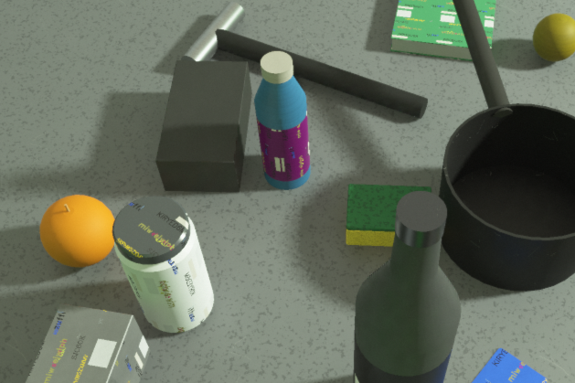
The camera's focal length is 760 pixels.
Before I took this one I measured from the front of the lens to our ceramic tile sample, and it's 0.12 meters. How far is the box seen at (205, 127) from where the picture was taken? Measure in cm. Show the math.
Real size ≈ 8.8 cm
Endpoints: (164, 121), (246, 131)
Apparent size = √((246 - 164)² + (131 - 121)²) = 83 px
Depth = focal length · real size / apparent size = 760 · 8.8 / 83 = 80.6 cm
